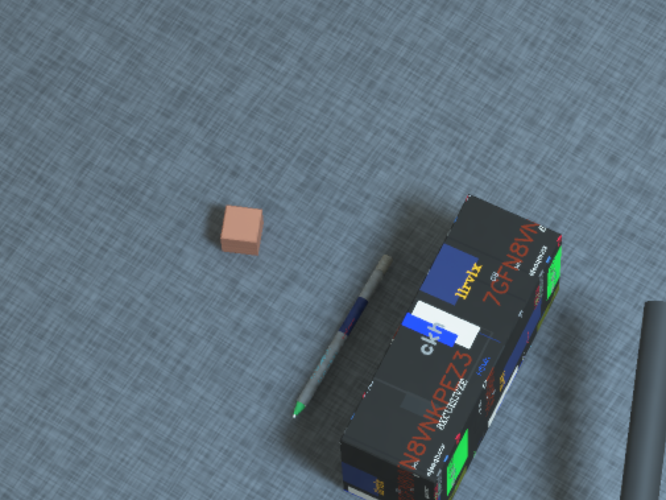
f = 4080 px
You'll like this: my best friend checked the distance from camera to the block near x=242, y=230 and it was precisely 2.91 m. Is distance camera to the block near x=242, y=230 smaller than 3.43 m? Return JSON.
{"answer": true}
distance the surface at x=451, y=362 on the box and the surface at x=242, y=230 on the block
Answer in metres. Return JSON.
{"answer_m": 0.21}
